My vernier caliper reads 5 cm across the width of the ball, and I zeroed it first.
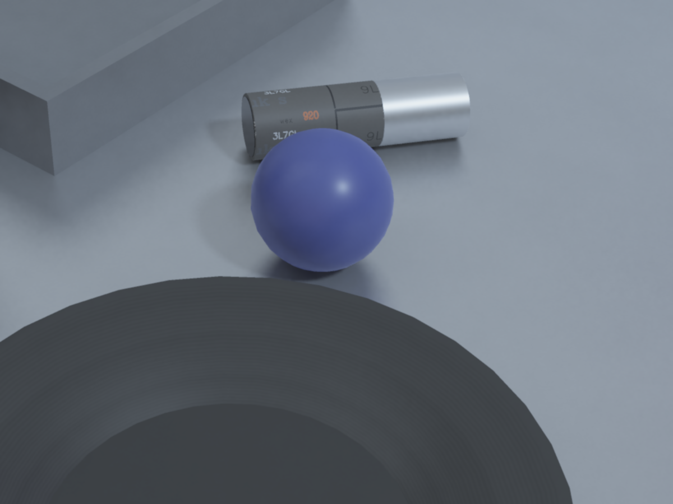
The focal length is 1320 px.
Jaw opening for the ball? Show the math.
True size: about 5.0 cm, as given
There's nothing to calculate: the width is 5.0 cm.
